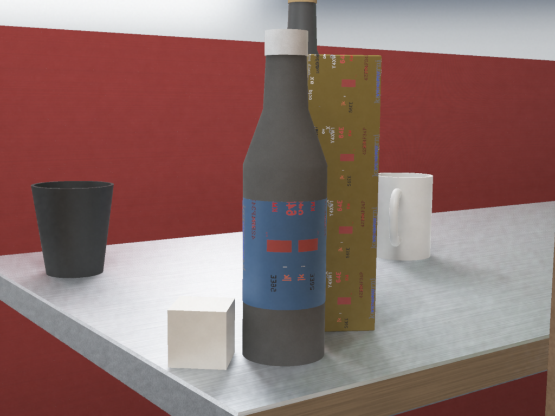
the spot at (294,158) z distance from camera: 542 mm
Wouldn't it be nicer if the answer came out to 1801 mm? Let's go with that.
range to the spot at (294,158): 542 mm
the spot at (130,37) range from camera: 1263 mm
